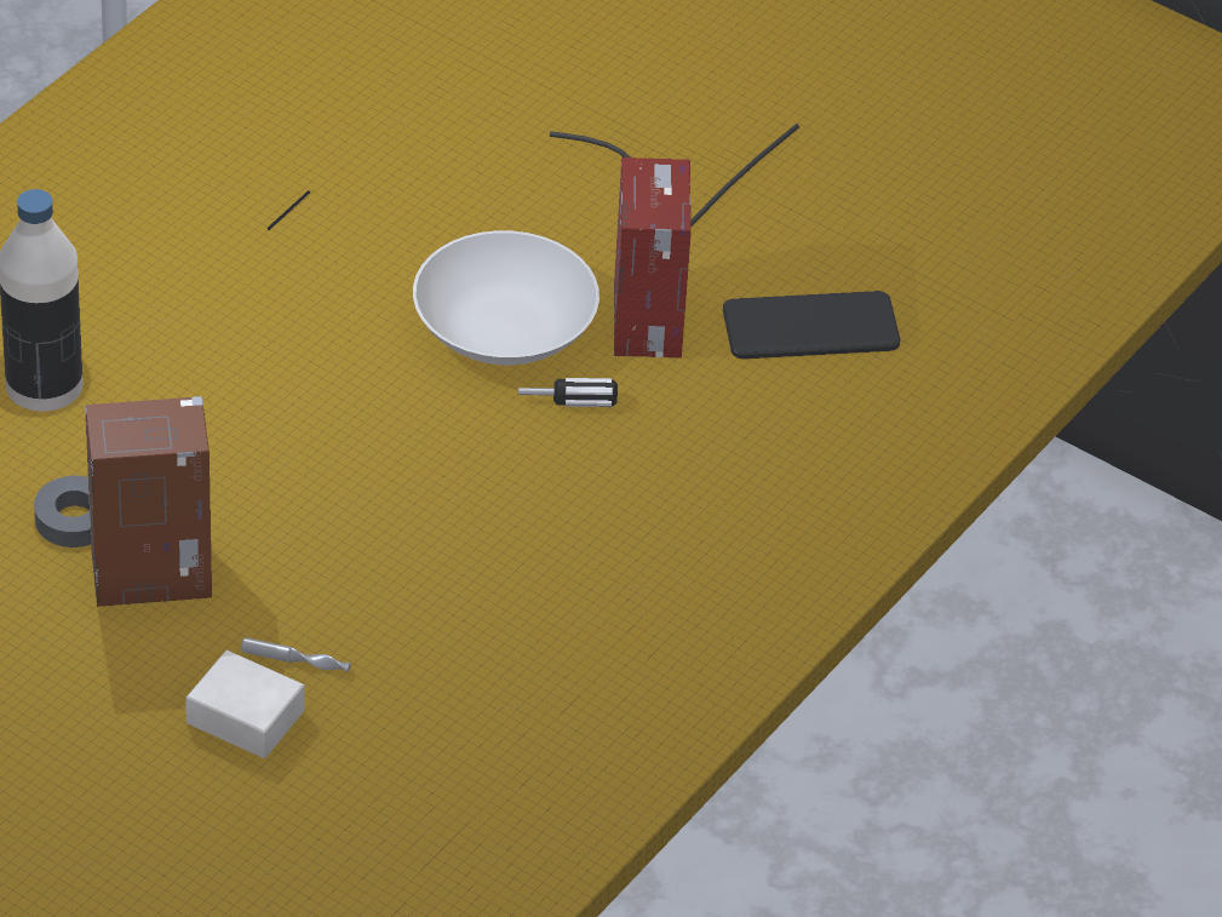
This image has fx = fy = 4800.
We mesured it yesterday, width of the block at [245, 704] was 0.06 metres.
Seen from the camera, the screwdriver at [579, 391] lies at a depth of 3.03 metres.
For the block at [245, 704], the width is 0.06 metres.
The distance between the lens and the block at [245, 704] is 2.82 metres.
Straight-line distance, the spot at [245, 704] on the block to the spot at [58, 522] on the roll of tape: 0.2 metres.
